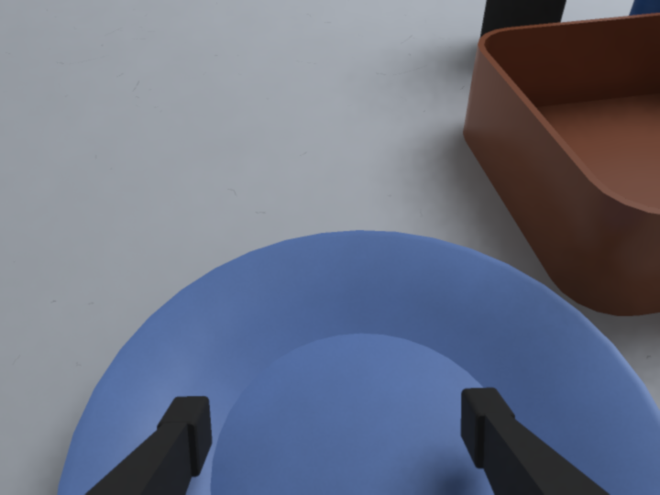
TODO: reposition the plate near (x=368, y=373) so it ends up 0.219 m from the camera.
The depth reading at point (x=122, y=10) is 0.424 m.
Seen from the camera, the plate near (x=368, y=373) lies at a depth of 0.173 m.
